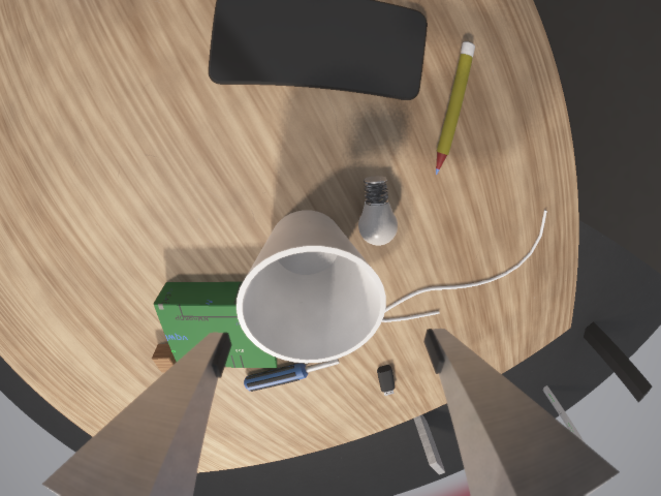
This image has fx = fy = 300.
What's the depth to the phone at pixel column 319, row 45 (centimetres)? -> The phone at pixel column 319, row 45 is at a depth of 15.9 cm.
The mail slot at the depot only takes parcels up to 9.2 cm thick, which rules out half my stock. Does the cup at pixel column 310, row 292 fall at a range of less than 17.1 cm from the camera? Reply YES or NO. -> NO
